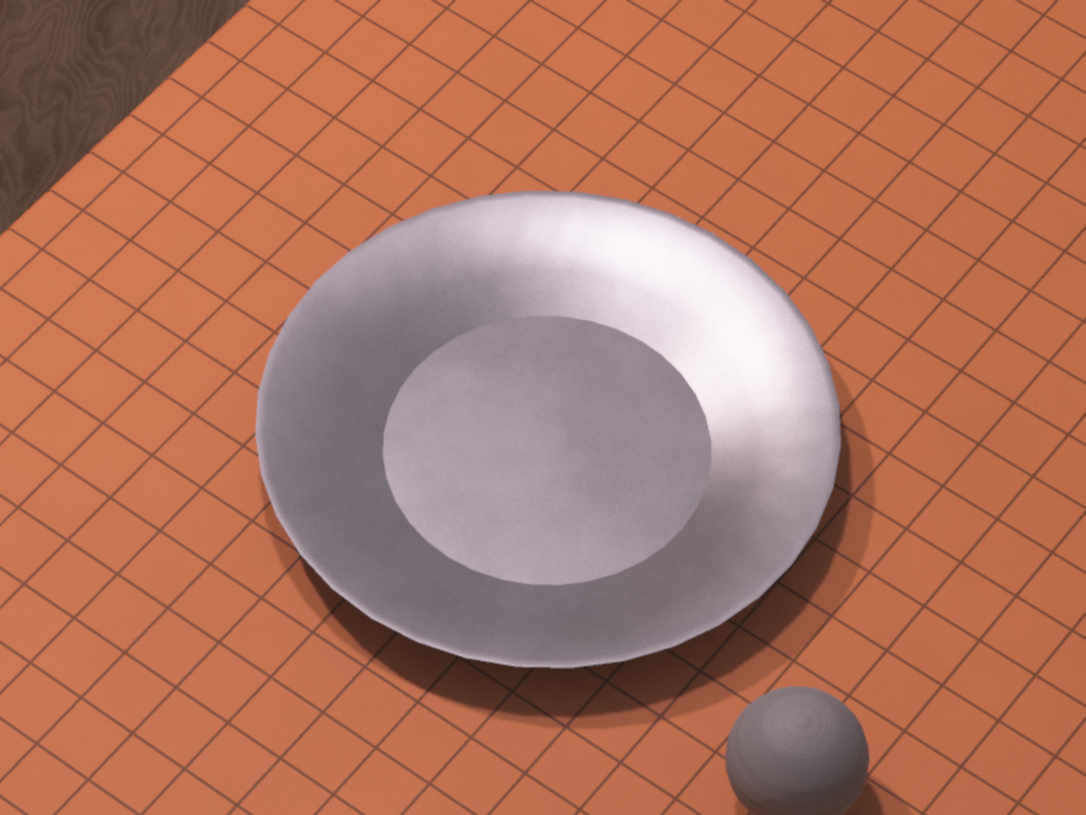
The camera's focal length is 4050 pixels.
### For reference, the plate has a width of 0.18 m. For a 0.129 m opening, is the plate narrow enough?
nope

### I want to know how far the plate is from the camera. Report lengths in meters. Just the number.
1.269

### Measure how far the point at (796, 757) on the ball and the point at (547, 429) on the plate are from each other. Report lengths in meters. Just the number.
0.16

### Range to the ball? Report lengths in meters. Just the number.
1.161

